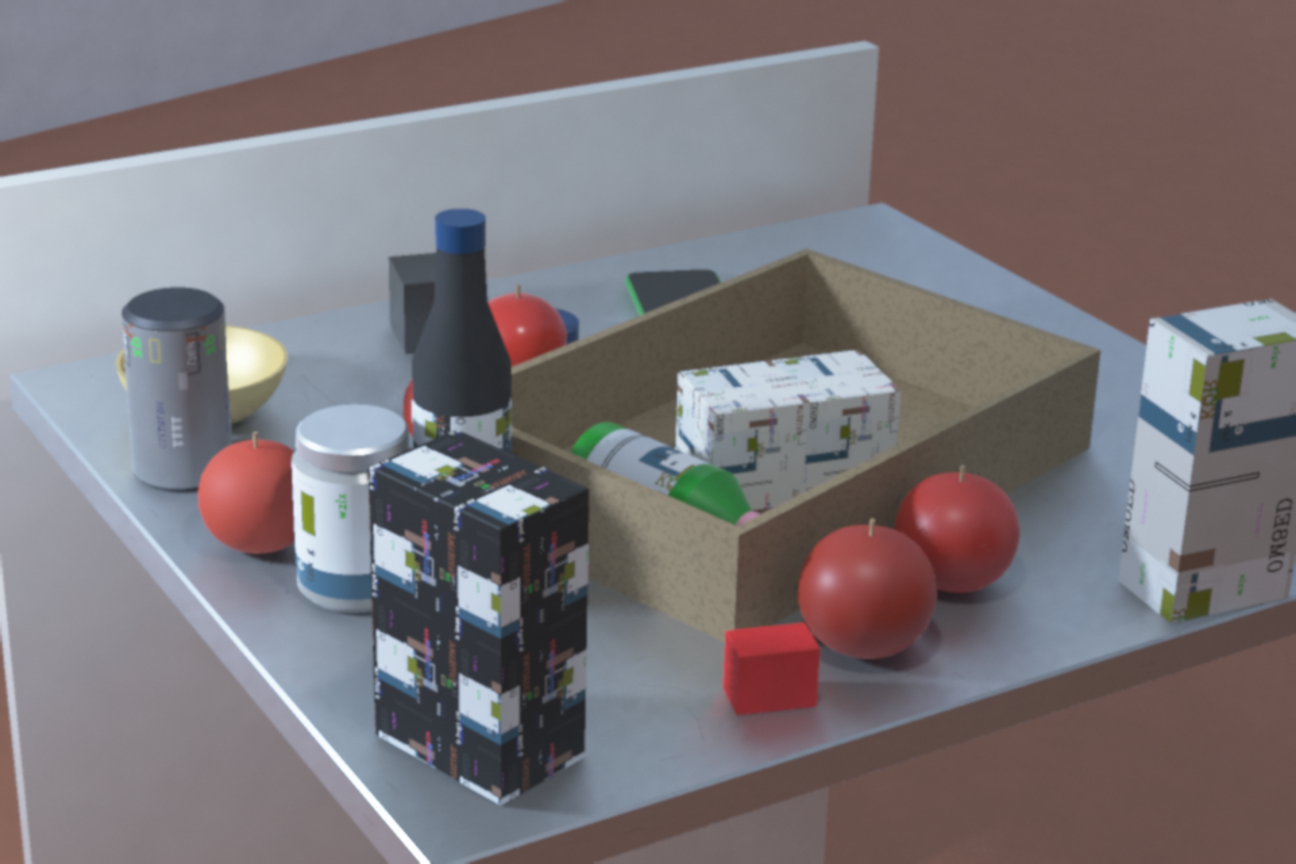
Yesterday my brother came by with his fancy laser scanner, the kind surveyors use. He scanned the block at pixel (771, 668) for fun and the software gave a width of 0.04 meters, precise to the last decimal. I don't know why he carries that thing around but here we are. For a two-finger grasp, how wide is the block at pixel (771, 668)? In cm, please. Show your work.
Physical size ≈ 4.0 cm (given)
Answer: 4.0 cm
